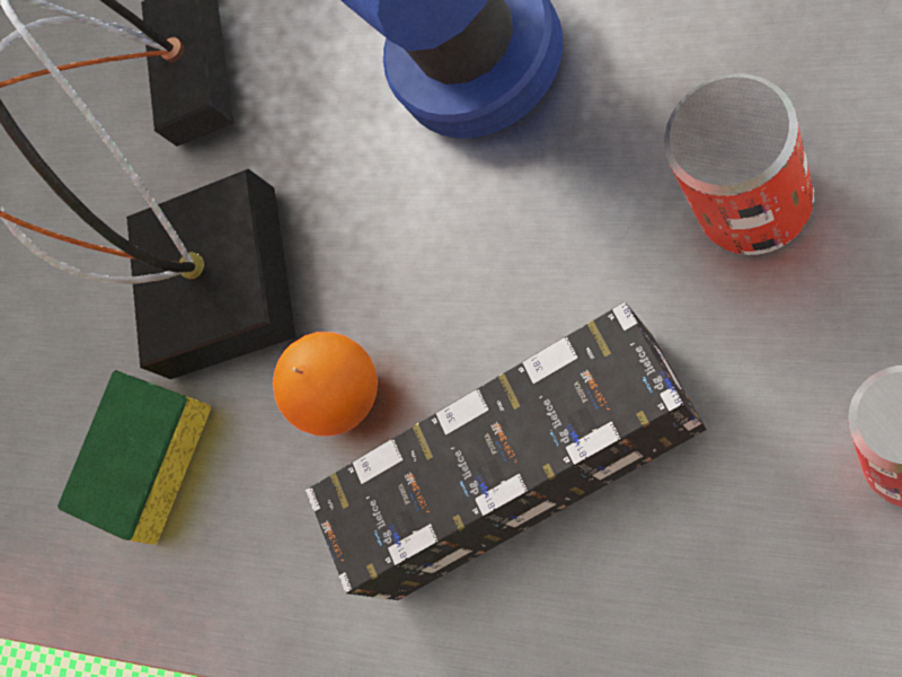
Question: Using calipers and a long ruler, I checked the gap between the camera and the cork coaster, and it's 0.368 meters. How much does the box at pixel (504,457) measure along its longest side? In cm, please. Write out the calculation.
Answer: Distance from the camera ~ 67.3 cm
Edge pixels: (331, 556), (668, 363)
Span in pixels = sqrt((668 - 331)**2 + (556 - 363)**2) = 388 px
Focal length ~ 1120 px
Real span = distance from the camera * span in pixels / focal length = 67.3 * 388 / 1120 = 23.3 cm
